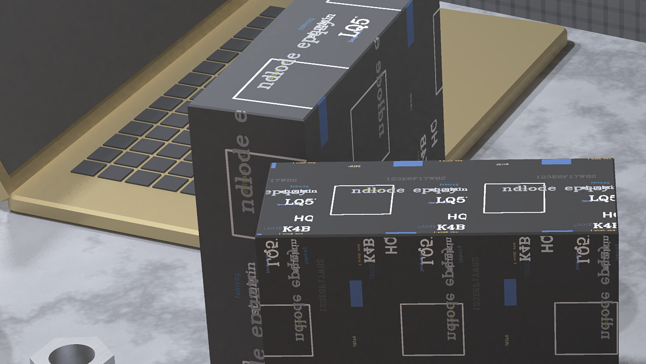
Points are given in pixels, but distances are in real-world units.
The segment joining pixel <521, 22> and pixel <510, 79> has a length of 9 cm.
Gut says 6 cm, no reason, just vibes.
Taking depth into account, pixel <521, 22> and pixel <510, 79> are 9 cm apart.
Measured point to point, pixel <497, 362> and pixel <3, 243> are 49 cm apart.
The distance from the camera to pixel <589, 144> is 150 cm.
